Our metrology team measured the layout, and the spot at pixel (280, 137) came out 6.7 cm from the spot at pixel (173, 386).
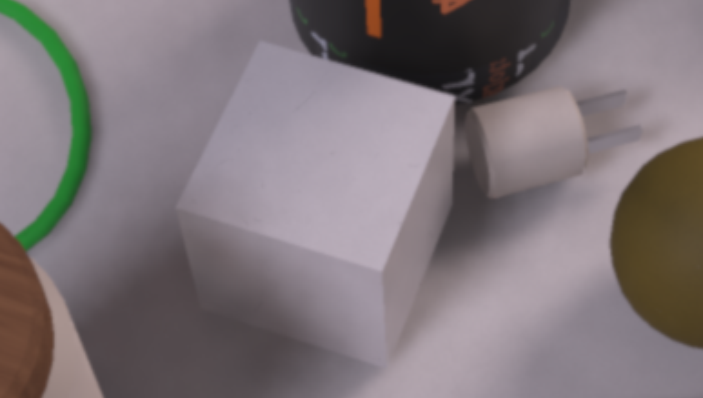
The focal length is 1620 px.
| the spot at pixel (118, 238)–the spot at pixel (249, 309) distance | 4.3 cm. |
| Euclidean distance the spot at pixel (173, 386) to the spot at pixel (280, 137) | 6.7 cm. |
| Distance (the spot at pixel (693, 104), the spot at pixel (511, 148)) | 6.1 cm. |
